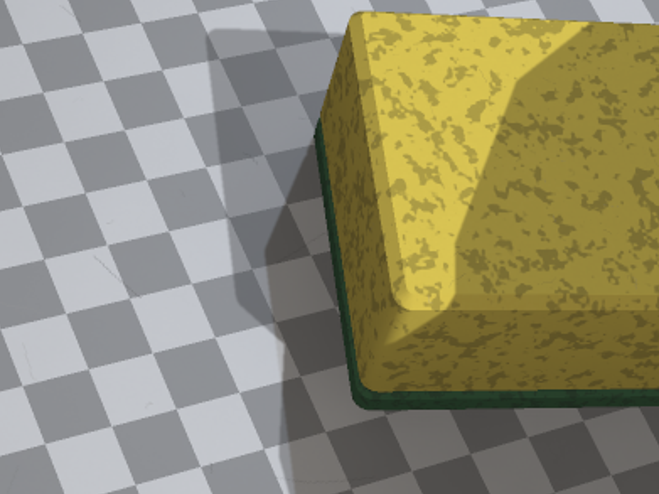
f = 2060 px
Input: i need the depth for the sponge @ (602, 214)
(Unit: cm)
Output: 36.6cm.
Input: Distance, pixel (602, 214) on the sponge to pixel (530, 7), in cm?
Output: 8.9cm.
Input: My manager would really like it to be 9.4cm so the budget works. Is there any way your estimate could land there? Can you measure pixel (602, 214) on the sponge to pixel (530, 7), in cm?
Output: 8.9cm.
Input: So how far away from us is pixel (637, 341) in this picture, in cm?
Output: 36.8cm.
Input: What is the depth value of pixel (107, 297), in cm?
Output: 38.2cm.
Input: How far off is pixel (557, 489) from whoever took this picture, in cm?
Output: 37.7cm.
